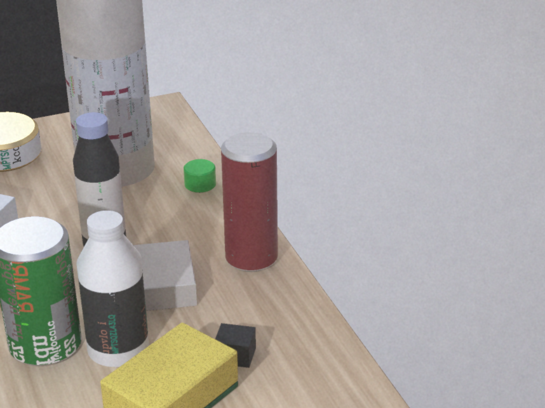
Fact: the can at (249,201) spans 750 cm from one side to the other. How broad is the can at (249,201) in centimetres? It looks closer to 5.2 cm, so I'd double-check that 750 cm.
